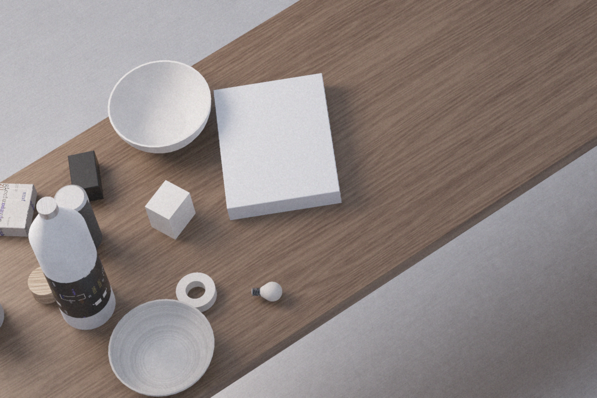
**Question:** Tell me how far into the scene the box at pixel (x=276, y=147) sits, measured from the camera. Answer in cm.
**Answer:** 324 cm.

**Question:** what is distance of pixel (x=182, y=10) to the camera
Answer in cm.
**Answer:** 426 cm.

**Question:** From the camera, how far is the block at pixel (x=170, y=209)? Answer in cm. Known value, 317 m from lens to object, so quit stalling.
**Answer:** It looks closer to 317 cm, so I'd double-check that 317 m.

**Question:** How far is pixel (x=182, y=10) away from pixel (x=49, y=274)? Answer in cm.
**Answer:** 136 cm.

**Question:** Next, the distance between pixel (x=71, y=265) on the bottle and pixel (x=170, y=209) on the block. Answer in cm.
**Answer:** 25 cm.

